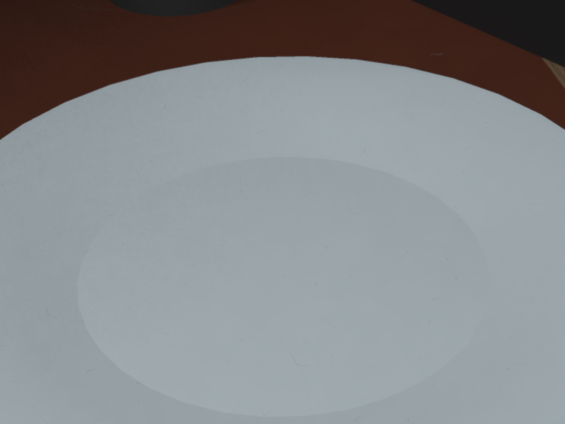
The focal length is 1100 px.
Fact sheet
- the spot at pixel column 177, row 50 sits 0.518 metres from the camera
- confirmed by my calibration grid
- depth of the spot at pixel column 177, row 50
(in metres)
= 0.518
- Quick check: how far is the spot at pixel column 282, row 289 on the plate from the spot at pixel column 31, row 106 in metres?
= 0.172
